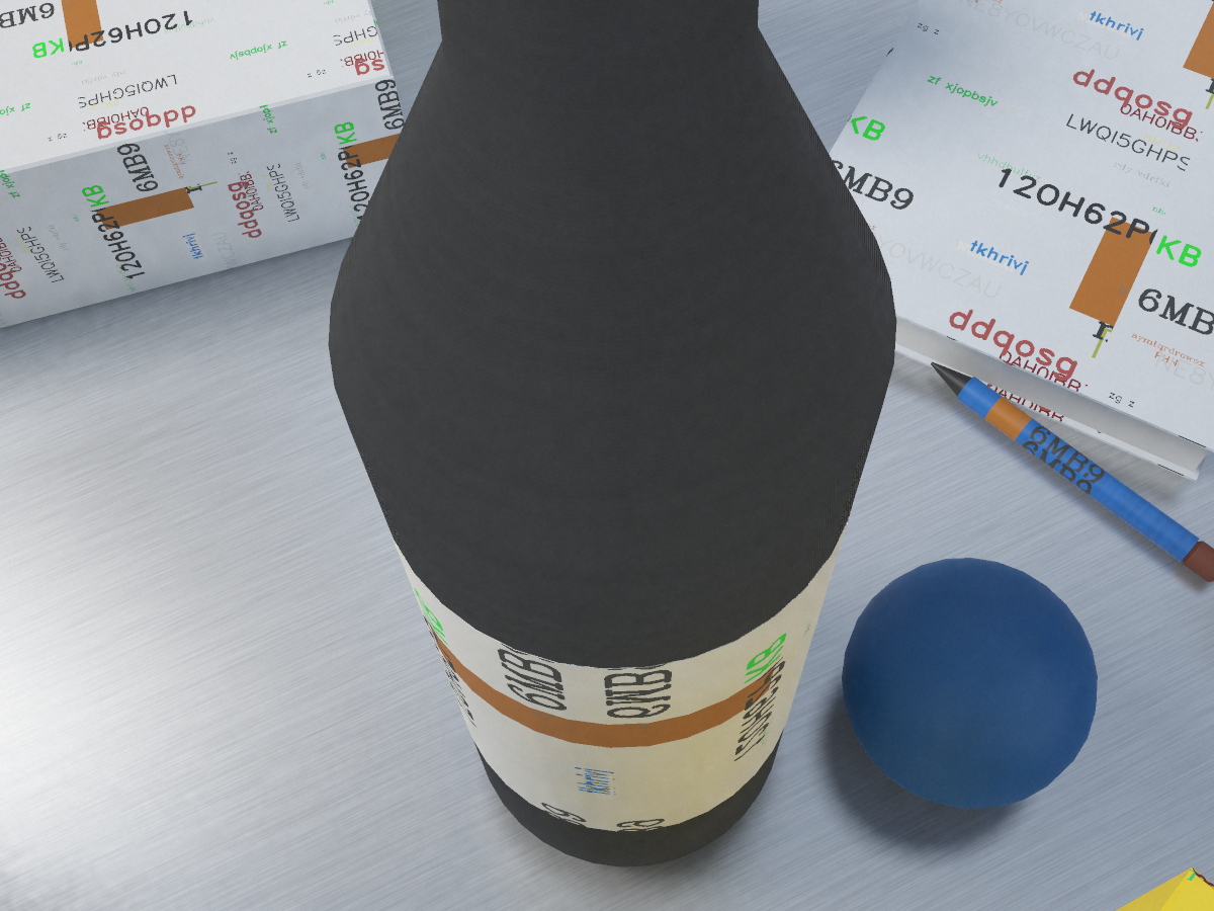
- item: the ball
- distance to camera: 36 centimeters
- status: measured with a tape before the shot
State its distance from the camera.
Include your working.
Distance ≈ 36.0 cm (your figure)
Answer: 36.0 cm
